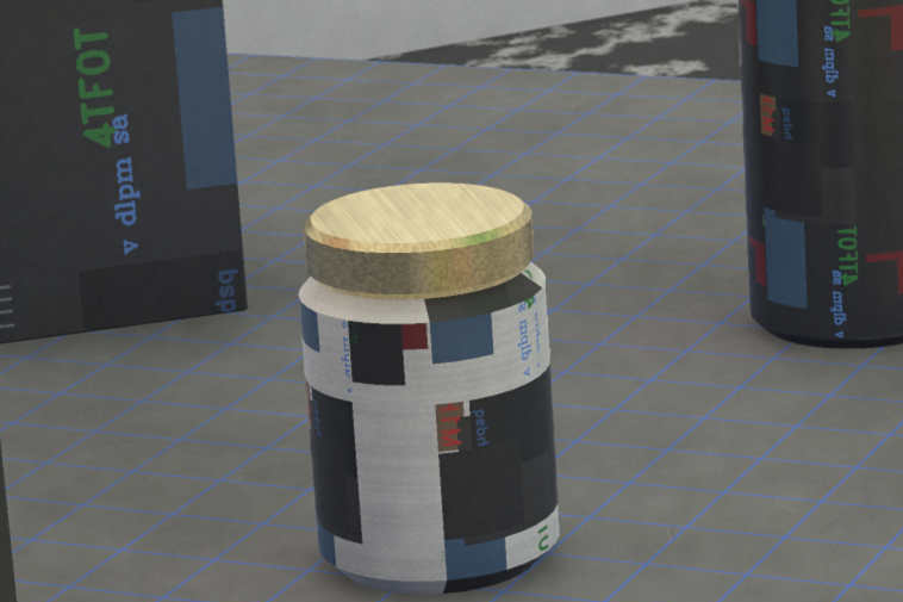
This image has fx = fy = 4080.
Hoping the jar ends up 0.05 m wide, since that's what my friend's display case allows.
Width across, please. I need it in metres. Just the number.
0.064
